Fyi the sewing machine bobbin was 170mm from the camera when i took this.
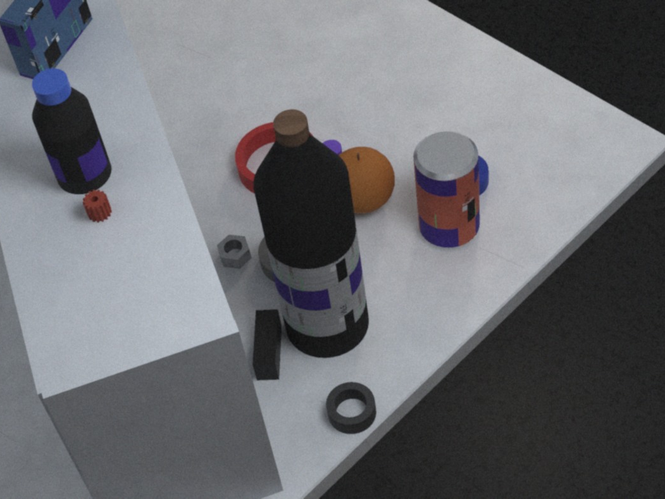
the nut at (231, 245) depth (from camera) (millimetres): 1481
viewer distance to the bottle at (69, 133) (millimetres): 1128
